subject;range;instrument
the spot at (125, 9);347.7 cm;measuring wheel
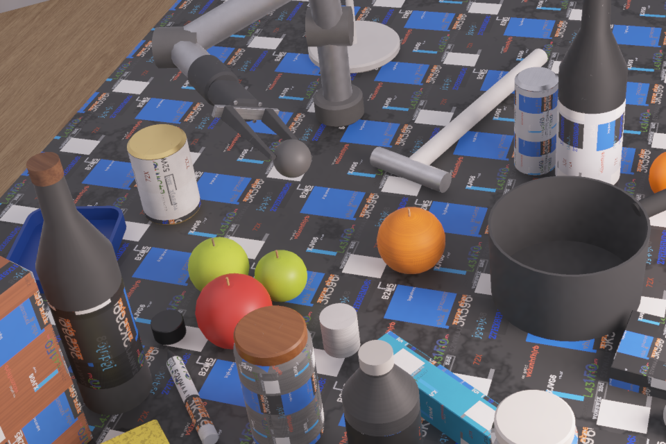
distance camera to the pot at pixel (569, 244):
127.1 cm
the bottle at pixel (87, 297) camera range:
104 cm
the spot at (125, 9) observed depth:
347.7 cm
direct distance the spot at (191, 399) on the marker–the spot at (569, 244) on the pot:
47.4 cm
